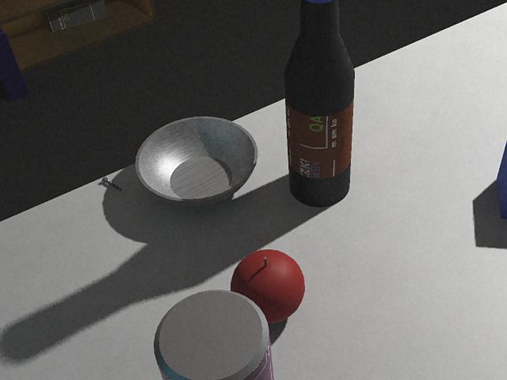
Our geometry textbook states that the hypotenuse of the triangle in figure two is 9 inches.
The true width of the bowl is 4.5 inches.
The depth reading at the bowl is 27.6 inches.
